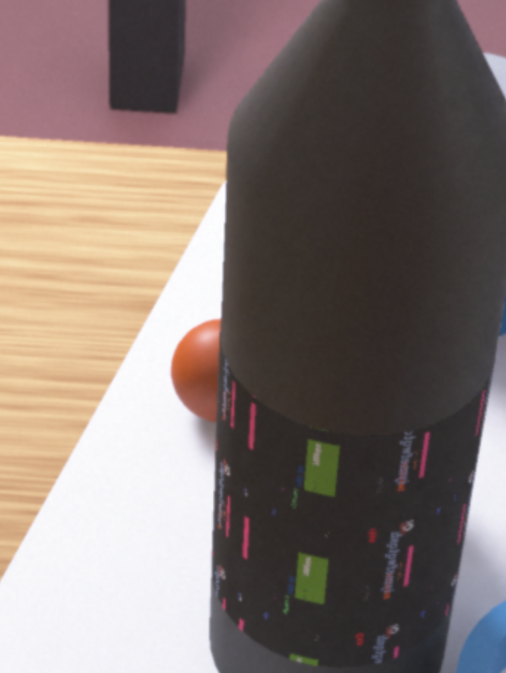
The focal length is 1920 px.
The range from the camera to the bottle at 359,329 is 55 centimeters.
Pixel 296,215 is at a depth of 53.1 centimeters.
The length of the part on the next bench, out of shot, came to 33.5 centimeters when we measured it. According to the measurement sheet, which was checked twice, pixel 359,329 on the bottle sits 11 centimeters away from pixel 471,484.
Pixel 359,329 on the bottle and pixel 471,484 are 11 centimeters apart.
